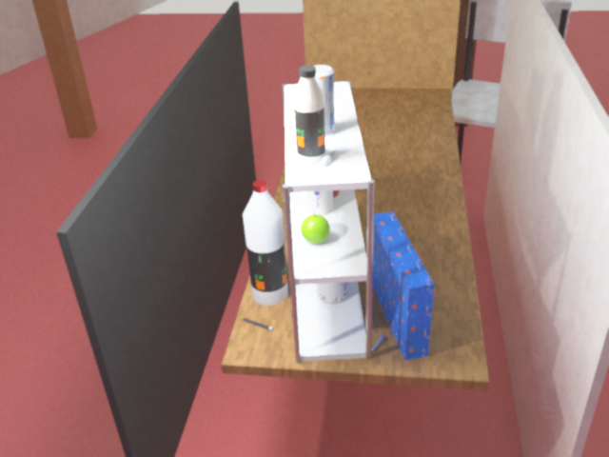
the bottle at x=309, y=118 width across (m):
0.05
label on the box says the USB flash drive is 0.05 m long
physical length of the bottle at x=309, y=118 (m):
0.18
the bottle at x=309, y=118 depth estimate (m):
1.19
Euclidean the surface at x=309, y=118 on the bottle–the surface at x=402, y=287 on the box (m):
0.4
